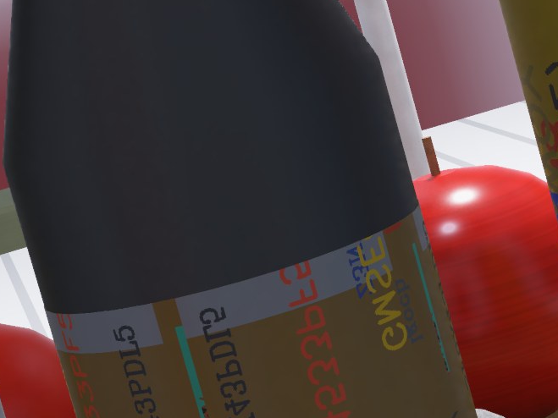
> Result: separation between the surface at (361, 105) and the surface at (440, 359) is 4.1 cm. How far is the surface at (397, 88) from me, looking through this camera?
The depth is 88.7 cm.
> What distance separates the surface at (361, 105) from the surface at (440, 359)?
I get 4.1 cm.
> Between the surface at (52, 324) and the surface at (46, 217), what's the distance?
2 cm
